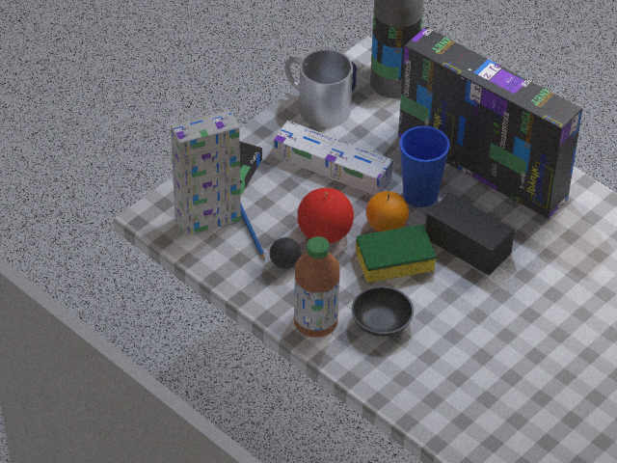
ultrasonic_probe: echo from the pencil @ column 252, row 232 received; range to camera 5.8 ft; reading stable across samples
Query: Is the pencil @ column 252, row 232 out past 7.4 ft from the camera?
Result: no
